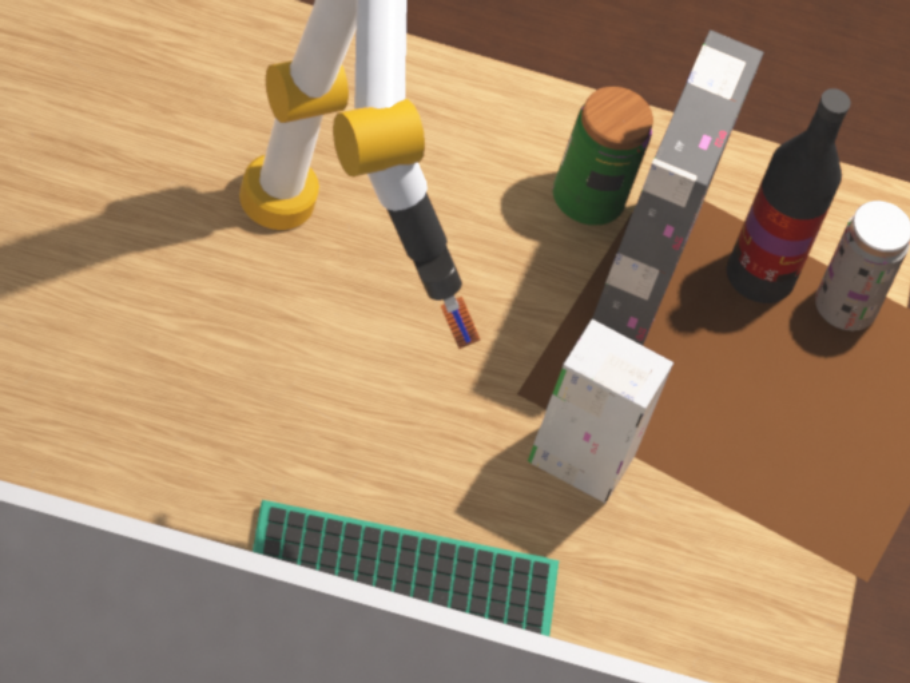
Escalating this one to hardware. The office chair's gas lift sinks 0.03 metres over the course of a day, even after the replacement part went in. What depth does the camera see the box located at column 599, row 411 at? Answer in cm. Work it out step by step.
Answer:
Actual size ≈ 9.8 cm
Edges: (554, 389), (643, 433)
Size in pixels = √((643 - 554)² + (433 - 389)²) = 99 px
Focal length ≈ 4290 px
Distance = focal length · actual size / size in pixels = 4290 · 9.8 / 99 = 424.7 cm
